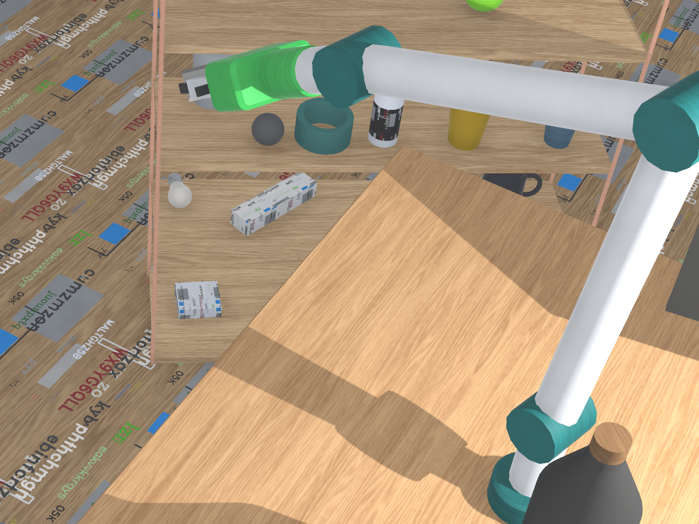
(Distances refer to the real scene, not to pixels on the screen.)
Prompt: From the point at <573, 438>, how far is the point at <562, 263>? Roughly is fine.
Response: about 41 cm

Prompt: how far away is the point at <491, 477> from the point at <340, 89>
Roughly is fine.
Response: about 42 cm

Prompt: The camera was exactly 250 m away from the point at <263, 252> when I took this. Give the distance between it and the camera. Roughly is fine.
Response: It looks closer to 254 cm, so I'd double-check that 250 m.

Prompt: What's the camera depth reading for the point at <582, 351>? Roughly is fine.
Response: about 120 cm

